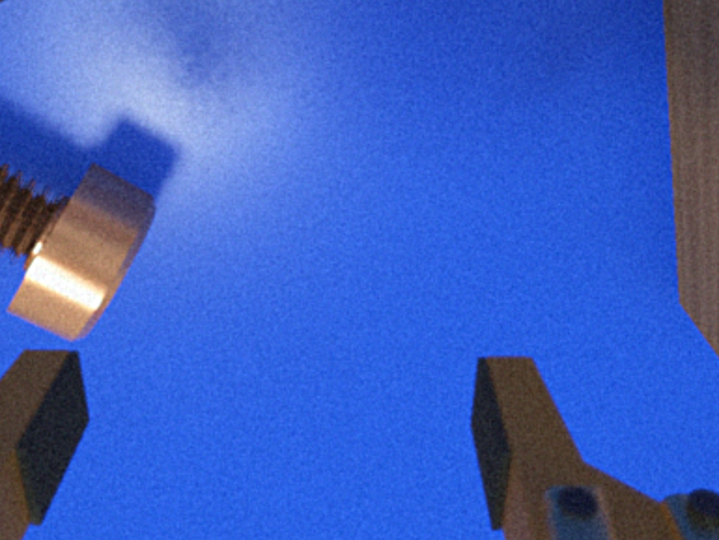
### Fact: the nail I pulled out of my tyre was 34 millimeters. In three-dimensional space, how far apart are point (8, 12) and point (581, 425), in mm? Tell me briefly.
Around 190 millimeters.

